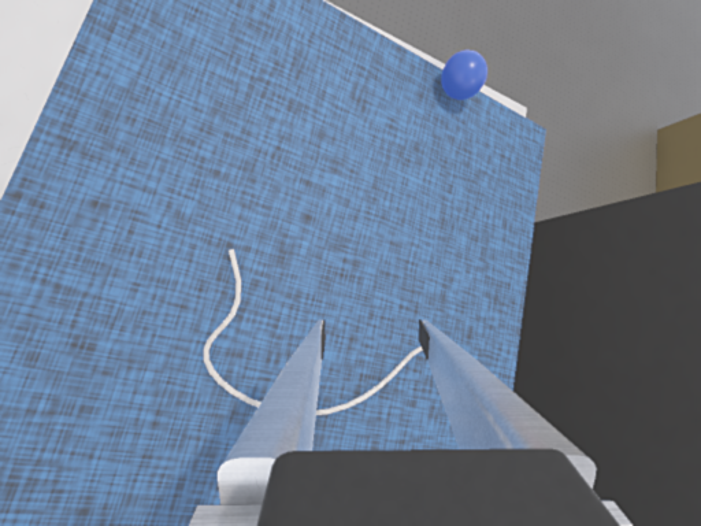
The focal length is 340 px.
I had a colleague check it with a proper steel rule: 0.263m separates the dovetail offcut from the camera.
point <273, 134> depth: 0.282m
